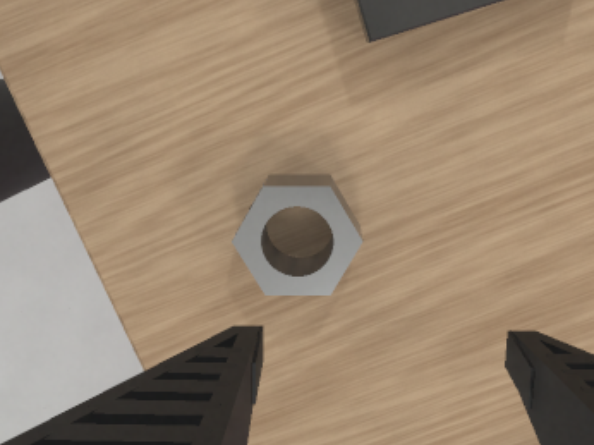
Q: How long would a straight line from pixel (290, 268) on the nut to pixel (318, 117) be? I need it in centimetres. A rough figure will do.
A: 5
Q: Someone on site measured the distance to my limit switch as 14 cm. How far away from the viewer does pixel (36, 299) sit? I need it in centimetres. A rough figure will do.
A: 106
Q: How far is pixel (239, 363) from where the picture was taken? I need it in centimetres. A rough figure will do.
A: 11
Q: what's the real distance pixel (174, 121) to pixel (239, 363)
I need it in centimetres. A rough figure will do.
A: 15
